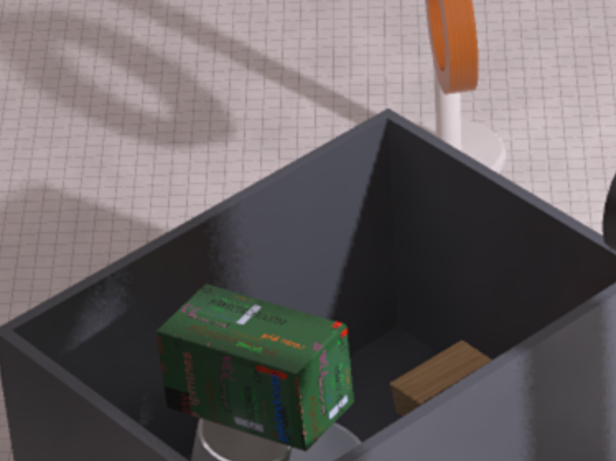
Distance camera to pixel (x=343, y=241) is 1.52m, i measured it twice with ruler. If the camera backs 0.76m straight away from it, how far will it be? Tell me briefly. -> That comes to 2.28m.
